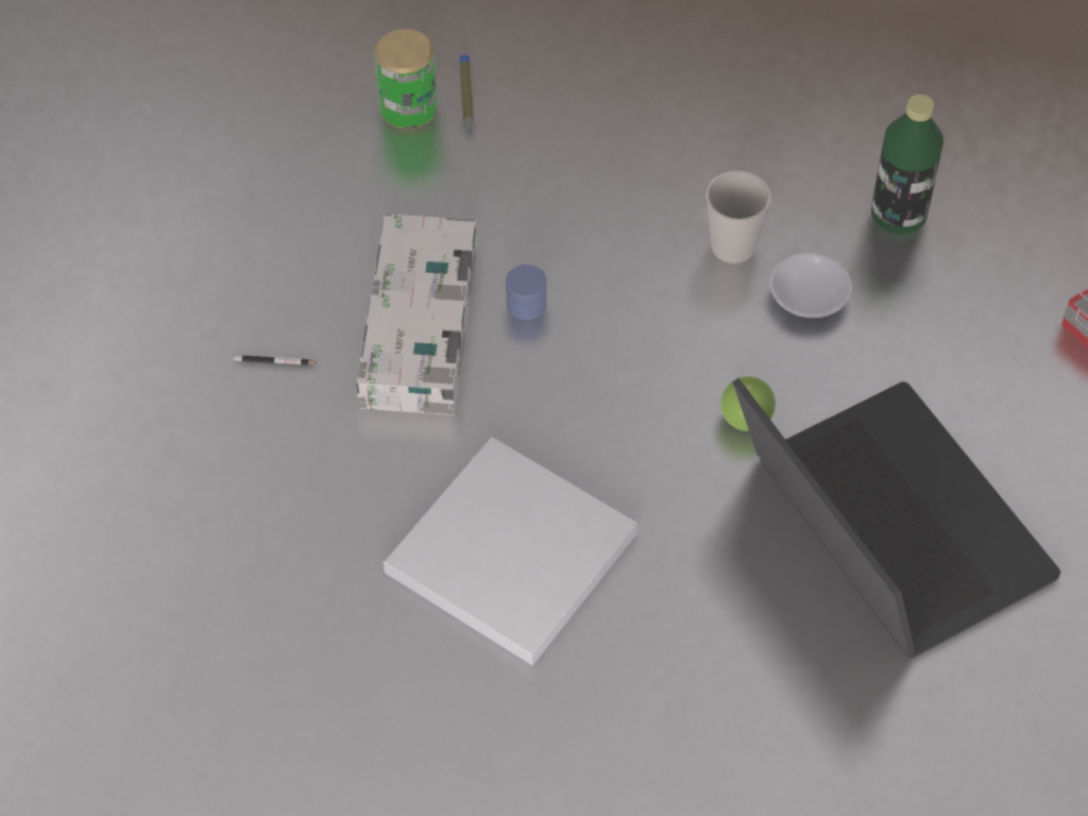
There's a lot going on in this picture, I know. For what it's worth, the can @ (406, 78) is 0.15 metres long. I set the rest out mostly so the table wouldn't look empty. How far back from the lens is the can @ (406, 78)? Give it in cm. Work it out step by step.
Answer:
Physical size = 15.0 cm (as stated)
Edge pixels: (402, 29), (409, 127)
Apparent size = sqrt((409 - 402)^2 + (127 - 29)^2) = 98 px
Focal length: about 2230 px
Depth = focal length * physical size / apparent size = 2230 * 15.0 / 98 = 341.3 cm
